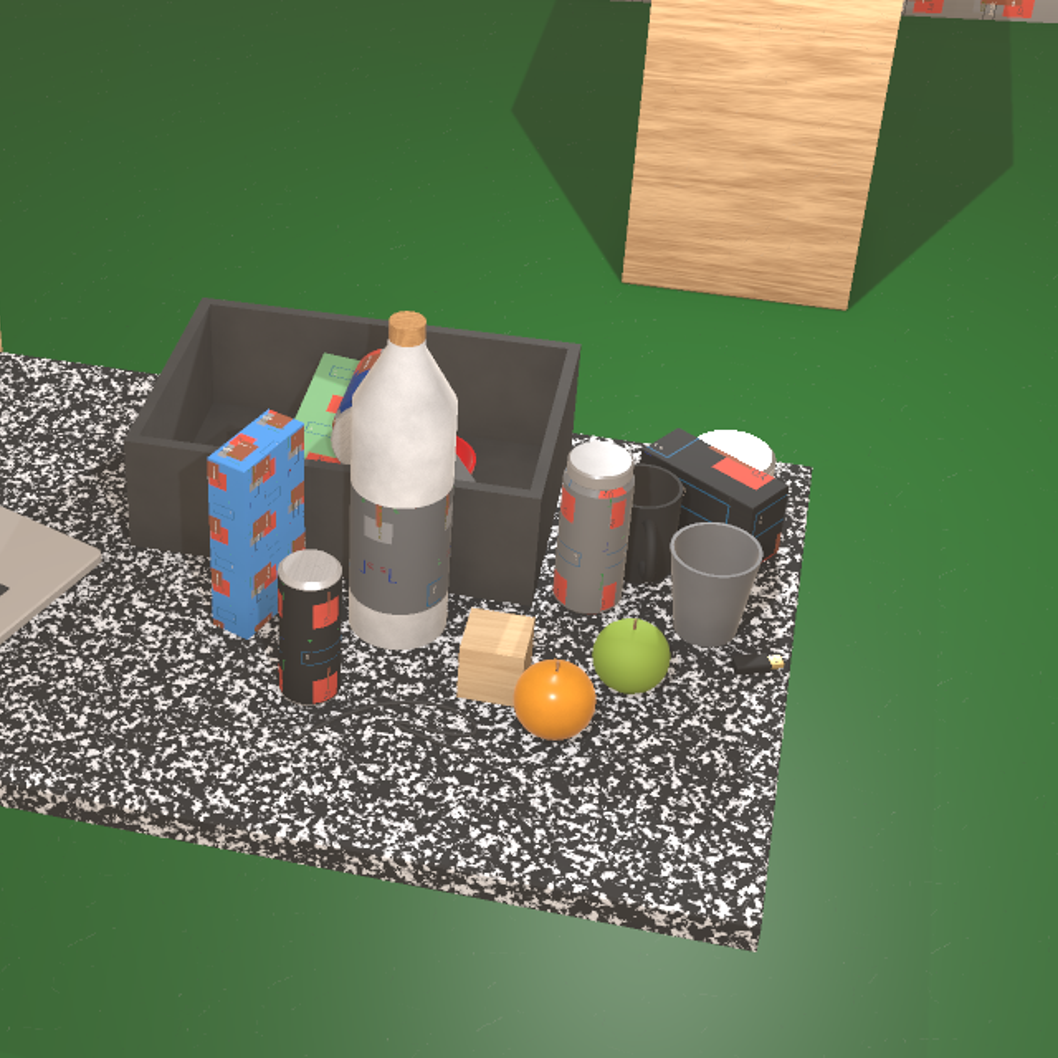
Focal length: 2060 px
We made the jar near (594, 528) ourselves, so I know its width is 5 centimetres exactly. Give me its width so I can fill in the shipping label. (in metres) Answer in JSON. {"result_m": 0.05}
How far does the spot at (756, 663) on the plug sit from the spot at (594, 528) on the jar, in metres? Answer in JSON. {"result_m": 0.15}
